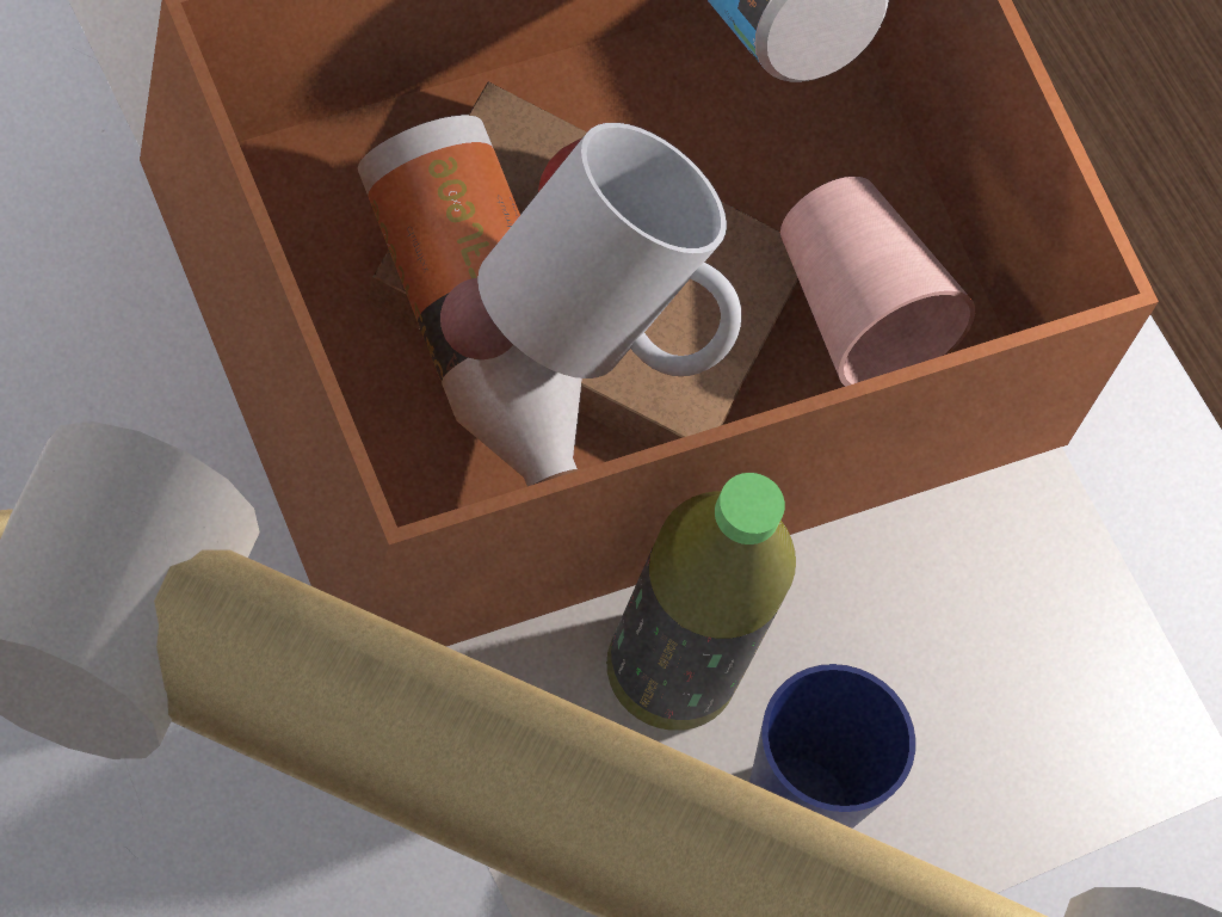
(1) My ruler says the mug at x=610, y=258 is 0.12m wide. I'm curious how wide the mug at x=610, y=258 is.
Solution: 0.12m
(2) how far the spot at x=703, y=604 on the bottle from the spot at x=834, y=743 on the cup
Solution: 0.16m
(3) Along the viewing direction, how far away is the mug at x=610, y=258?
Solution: 2.08m
